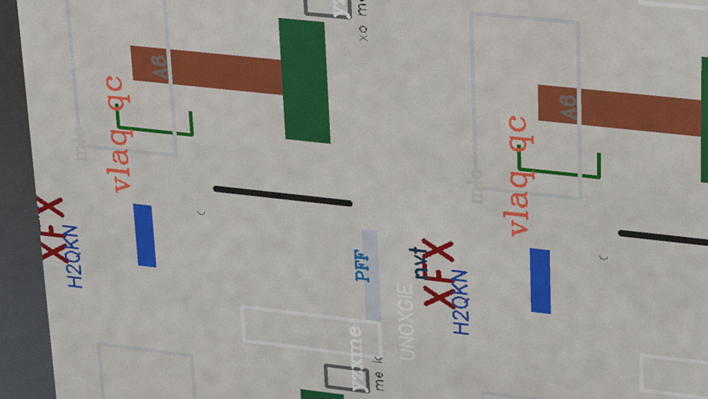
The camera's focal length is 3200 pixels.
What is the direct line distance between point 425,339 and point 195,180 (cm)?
7.1

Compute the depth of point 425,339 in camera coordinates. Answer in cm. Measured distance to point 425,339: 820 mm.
82

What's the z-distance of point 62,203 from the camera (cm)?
83.6

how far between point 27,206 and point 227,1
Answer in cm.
35.9

